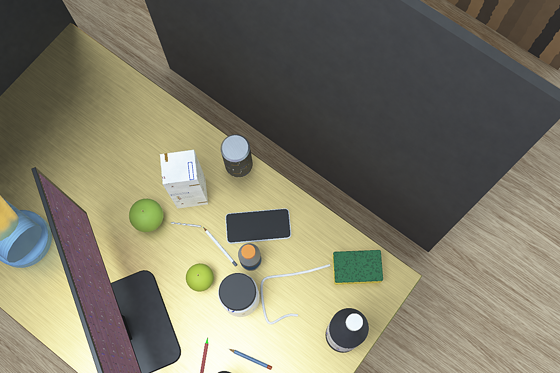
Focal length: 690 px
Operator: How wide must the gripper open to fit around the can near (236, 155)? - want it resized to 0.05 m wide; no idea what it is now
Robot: It's about 0.06 m across.
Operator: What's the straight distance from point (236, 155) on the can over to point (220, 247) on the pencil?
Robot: 0.22 m or so.
